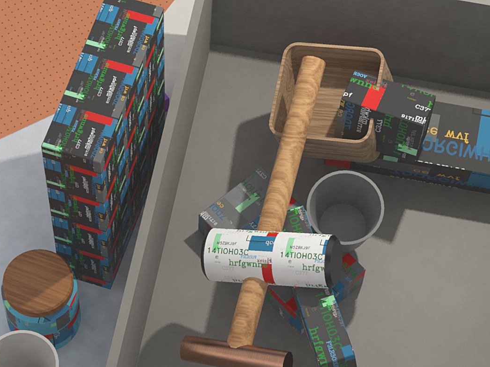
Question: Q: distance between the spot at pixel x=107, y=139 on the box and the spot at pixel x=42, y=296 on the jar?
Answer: 0.21 m

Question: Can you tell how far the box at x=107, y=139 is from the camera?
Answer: 1.56 m

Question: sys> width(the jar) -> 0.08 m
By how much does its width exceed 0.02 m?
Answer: 0.06 m

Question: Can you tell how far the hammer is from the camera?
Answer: 1.77 m

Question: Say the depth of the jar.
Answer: 1.77 m

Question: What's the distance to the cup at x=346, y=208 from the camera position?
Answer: 1.88 m

